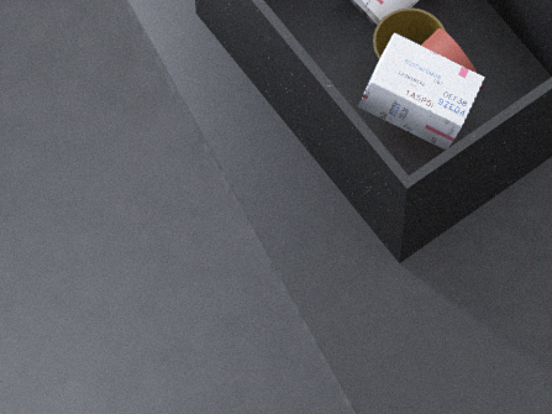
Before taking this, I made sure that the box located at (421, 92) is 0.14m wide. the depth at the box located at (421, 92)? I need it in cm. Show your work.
Physical size = 14.0 cm (as stated)
Opposite edges: (376, 69), (465, 114)
Size in the image = sqrt((465 - 376)^2 + (114 - 69)^2) = 100 px
Focal length: about 3230 px
Depth = focal length * physical size / size in the image = 3230 * 14.0 / 100 = 452.2 cm
